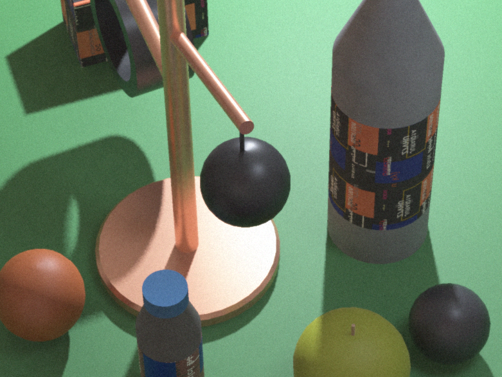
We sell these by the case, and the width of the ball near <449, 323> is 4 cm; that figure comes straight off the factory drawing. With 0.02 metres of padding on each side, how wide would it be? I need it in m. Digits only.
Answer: 0.08
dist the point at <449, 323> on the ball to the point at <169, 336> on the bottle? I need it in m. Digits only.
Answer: 0.144
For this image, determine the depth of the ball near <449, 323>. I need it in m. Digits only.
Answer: 0.811
